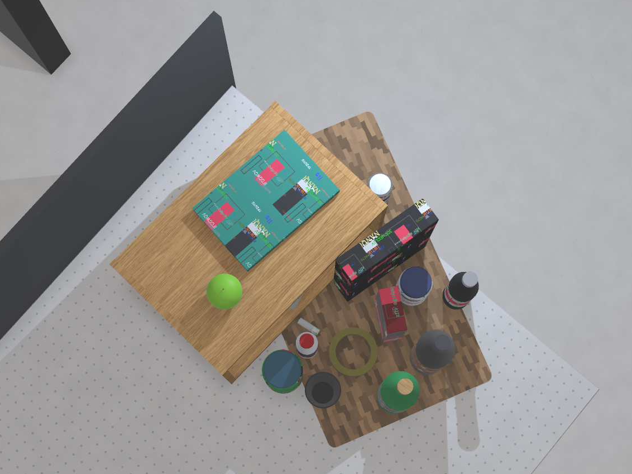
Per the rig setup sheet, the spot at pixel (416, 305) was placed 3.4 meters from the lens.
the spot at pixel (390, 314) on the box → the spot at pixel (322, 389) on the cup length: 0.36 meters.
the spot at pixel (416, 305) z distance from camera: 3.4 meters.
